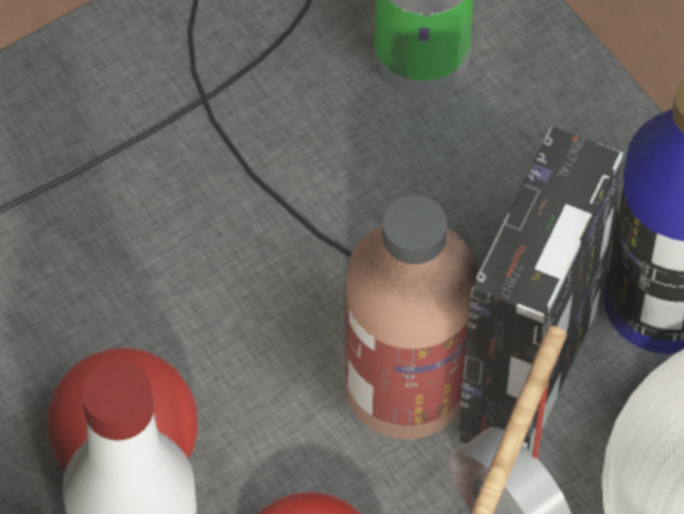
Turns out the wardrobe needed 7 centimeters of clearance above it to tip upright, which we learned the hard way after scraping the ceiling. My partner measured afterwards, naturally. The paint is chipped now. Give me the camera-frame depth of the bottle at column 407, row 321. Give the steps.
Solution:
True size ≈ 5.9 cm
Edges: (346, 309), (468, 324)
Apparent size = √((468 − 346)² + (324 − 309)²) = 123 px
Focal length ≈ 3010 px
Depth = focal length × true size / apparent size = 3010 × 5.9 / 123 = 144.4 cm
